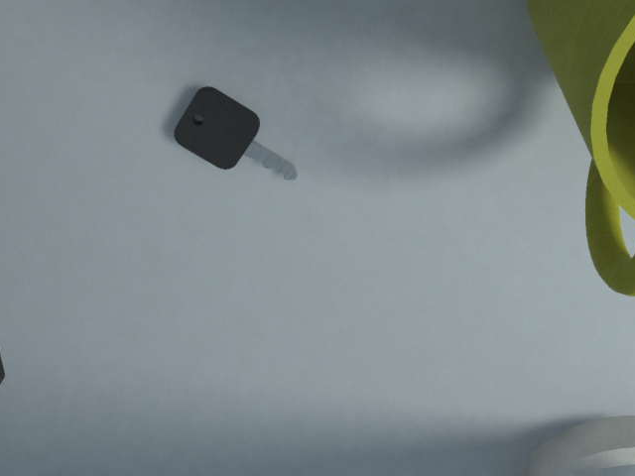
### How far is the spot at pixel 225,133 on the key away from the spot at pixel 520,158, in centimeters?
10

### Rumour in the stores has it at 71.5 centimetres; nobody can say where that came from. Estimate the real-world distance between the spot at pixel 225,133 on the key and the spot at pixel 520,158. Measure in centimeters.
10

